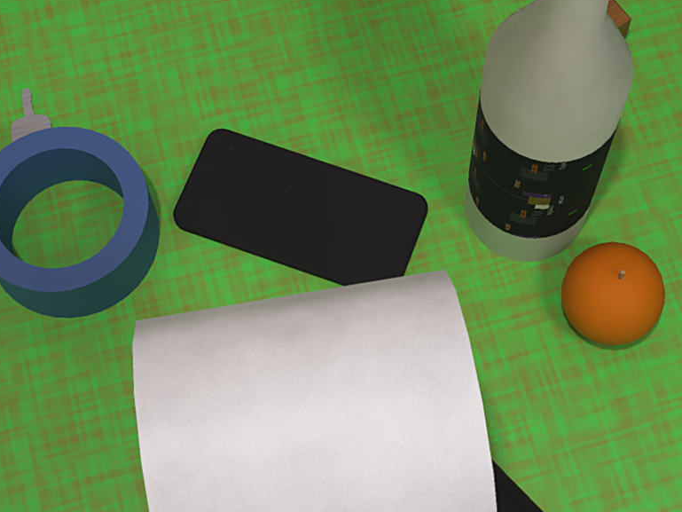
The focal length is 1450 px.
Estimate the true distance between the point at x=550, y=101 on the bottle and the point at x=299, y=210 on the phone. 23.7 centimetres
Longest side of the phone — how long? 14.7 centimetres
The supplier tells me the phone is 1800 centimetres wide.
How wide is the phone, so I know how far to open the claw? I think there's been a mix-up: it looks like 7.1 centimetres, not 1800 centimetres.
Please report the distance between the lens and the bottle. 71.2 centimetres
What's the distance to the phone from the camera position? 89.6 centimetres
